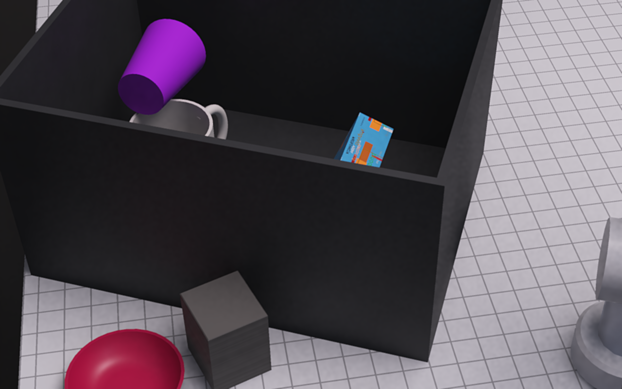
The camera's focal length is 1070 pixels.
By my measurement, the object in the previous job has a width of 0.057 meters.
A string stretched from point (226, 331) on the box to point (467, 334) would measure 0.236 meters.
